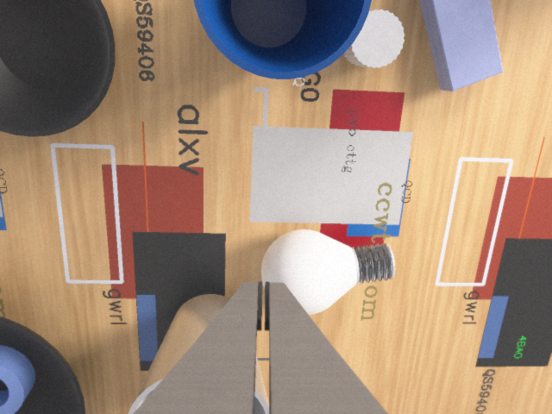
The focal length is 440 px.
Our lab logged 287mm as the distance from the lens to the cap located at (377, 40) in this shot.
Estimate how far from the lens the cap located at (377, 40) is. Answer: 287mm
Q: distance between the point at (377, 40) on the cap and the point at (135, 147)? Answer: approximately 186mm
